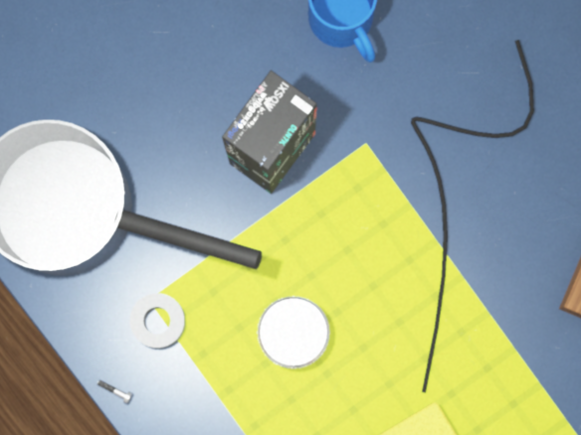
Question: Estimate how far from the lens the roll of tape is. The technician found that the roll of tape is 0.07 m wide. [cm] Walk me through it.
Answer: Physical span ≈ 7.0 cm (as stated)
Edges: (138, 301), (177, 340)
Span in the image = sqrt((177 - 138)^2 + (340 - 301)^2) = 55 px
Focal length ≈ 1320 px
Distance = focal length * physical span / span in the image = 1320 * 7.0 / 55 = 168.0 cm
